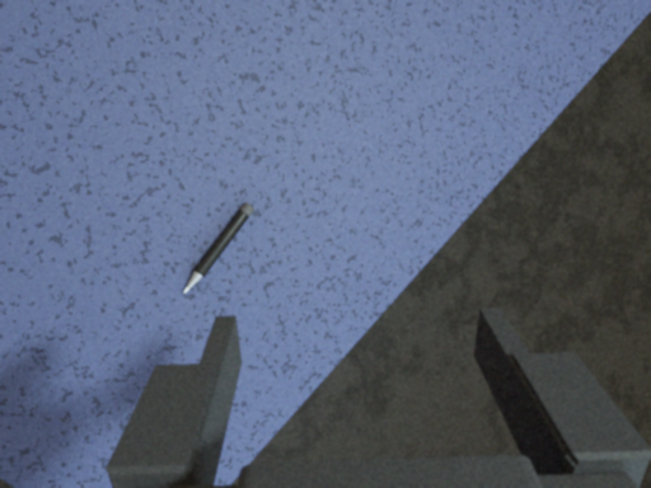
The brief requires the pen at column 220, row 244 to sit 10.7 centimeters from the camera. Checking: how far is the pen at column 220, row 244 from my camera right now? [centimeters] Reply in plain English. The pen at column 220, row 244 is at a depth of 38.1 centimeters.
